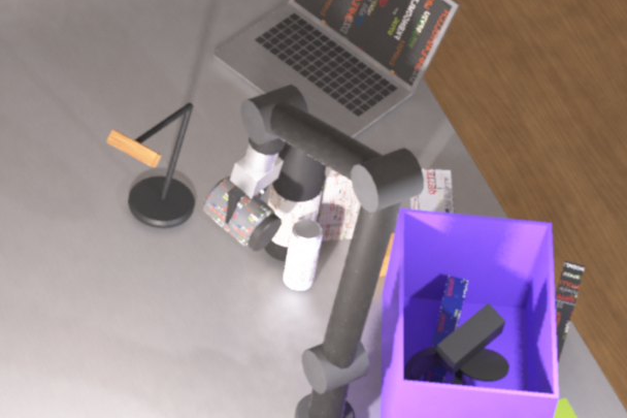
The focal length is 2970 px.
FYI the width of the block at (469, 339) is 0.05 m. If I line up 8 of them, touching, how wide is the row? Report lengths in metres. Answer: 0.4 m
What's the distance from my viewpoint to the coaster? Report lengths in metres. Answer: 4.8 m
